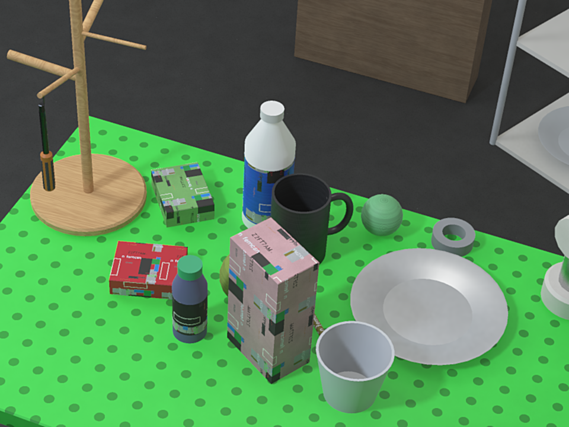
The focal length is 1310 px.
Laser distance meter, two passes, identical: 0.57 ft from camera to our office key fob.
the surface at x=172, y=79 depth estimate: 10 ft.
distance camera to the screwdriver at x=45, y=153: 5 ft.
